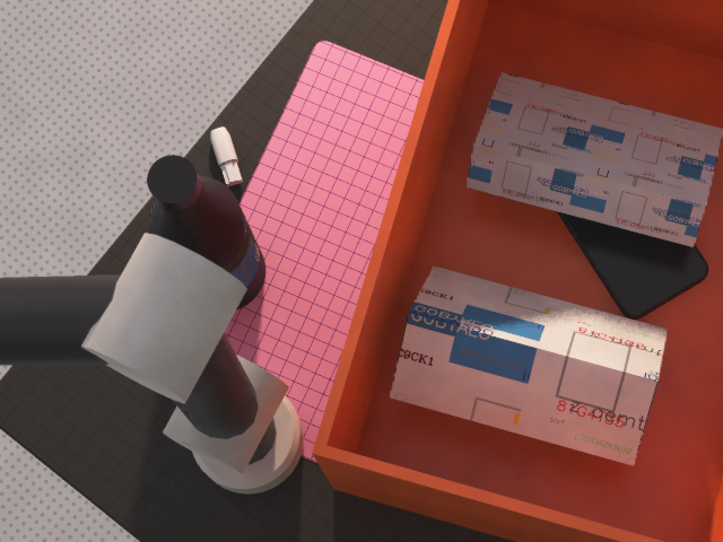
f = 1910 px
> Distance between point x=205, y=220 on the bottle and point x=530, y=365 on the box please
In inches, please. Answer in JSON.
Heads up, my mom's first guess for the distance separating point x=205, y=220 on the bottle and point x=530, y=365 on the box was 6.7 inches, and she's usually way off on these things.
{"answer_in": 9}
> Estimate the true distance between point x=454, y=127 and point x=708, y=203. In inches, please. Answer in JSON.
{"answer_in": 7.4}
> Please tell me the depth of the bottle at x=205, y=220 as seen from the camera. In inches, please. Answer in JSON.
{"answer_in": 46.8}
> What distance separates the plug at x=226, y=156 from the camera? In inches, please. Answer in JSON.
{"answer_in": 53.8}
